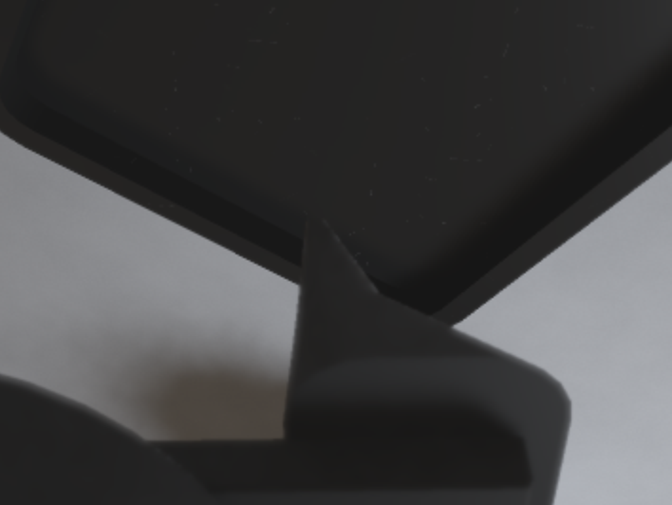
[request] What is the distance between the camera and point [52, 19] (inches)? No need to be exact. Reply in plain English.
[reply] About 7 inches.
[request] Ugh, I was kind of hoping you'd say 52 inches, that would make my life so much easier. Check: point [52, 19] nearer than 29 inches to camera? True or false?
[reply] True
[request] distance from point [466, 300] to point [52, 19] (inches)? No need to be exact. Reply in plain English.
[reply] 5 inches
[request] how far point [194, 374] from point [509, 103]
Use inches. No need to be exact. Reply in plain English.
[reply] I get 6 inches.
